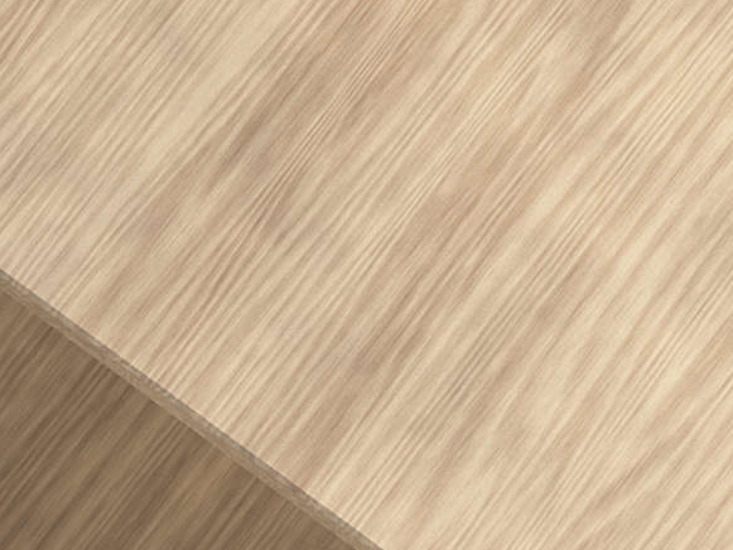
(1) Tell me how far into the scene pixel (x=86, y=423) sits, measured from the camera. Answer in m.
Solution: 2.27
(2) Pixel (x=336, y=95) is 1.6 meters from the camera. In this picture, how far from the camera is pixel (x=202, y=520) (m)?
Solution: 2.17
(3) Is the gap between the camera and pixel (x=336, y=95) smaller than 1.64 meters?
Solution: Yes
